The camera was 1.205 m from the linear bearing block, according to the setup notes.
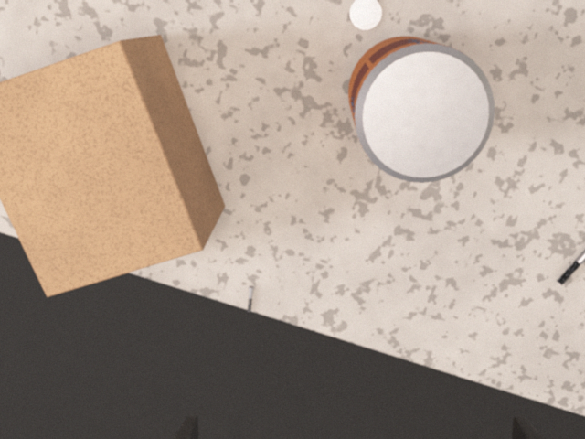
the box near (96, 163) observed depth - 0.374 m
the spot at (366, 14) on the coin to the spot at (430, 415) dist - 1.254 m
